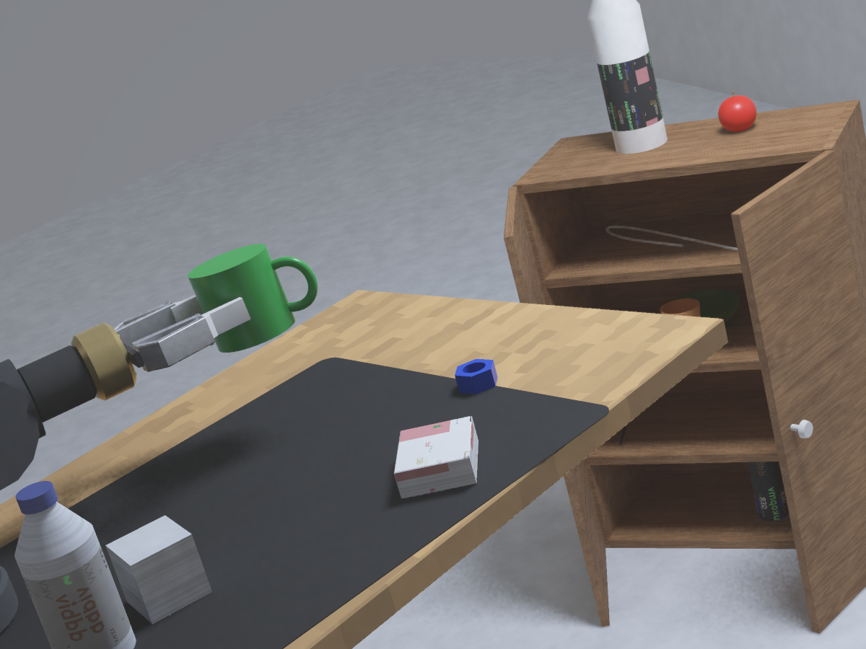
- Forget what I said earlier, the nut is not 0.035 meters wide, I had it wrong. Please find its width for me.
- 0.041 meters.
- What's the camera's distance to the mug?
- 1.511 meters.
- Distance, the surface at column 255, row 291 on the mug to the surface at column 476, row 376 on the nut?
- 0.239 meters.
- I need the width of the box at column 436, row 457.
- 0.079 meters.
